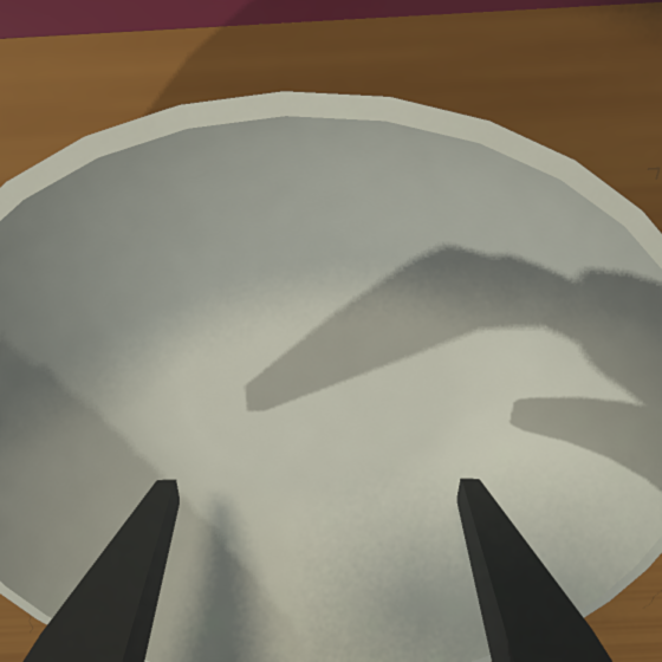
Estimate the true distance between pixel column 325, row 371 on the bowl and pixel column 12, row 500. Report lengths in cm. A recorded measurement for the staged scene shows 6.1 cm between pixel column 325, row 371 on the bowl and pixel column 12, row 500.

6.1

